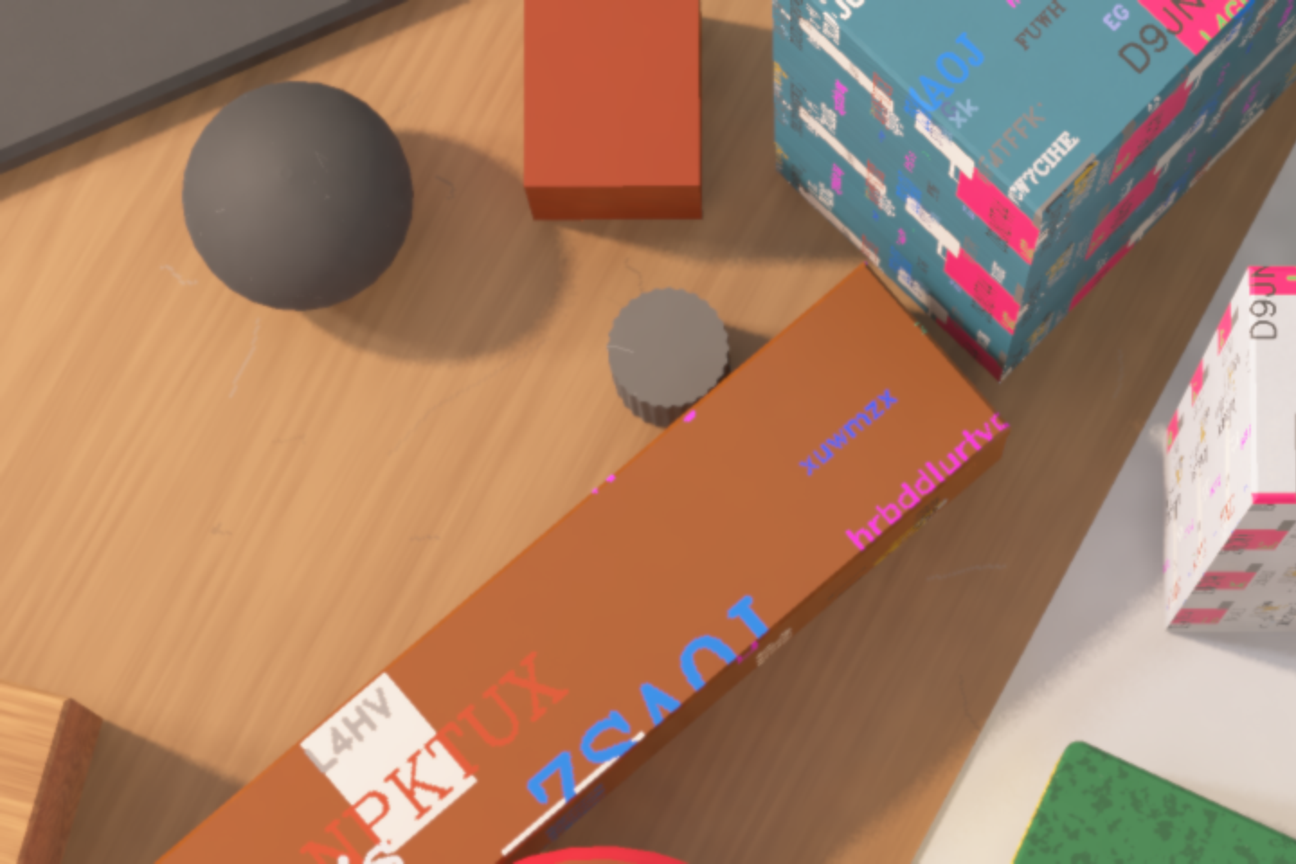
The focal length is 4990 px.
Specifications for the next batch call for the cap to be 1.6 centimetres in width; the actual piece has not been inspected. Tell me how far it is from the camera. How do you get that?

Actual size ≈ 2.3 cm
Edges: (618, 389), (713, 309)
Apparent size = √((713 - 618)² + (389 - 309)²) = 124 px
Depth = focal length · actual size / apparent size = 4990 · 2.3 / 124 = 92.6 cm
